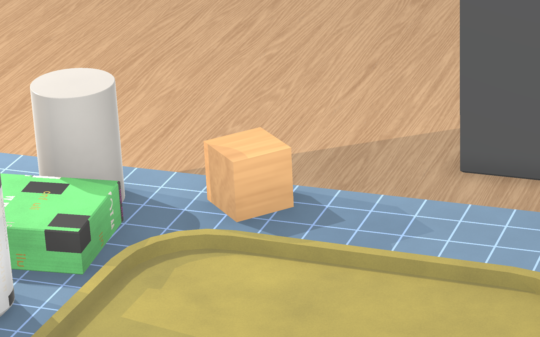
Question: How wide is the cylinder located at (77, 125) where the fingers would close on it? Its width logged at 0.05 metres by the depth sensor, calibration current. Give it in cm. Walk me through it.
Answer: Physical span ≈ 5.0 cm (as stated)
Answer: 5.0 cm
